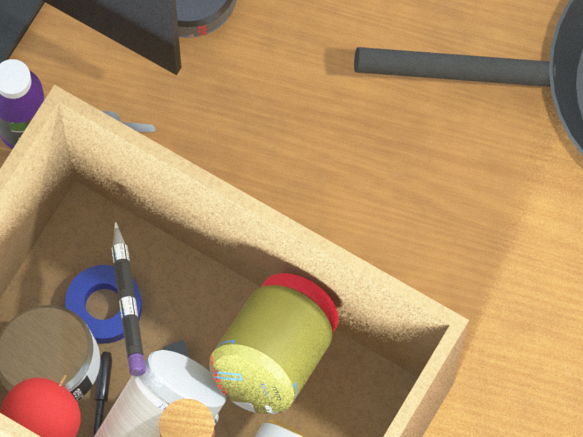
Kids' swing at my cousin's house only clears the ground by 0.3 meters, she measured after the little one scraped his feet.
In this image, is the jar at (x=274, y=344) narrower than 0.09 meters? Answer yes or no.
yes
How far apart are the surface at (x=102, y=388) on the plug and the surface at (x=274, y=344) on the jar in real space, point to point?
around 0.21 meters
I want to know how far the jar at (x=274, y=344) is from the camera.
around 2.52 meters
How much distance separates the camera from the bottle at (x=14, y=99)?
around 2.63 meters
